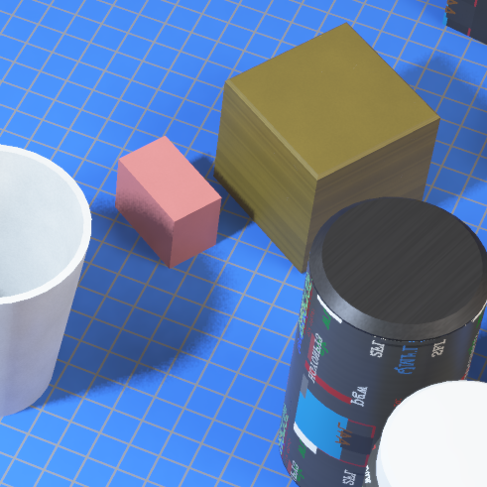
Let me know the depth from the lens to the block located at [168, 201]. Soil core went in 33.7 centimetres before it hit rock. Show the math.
Actual size ≈ 5.2 cm
Edge pixels: (126, 154), (207, 247)
Apparent size = sqrt((207 - 126)^2 + (247 - 154)^2) = 123 px
Focal length ≈ 2570 px
Distance = focal length * actual size / apparent size = 2570 * 5.2 / 123 = 108.7 cm
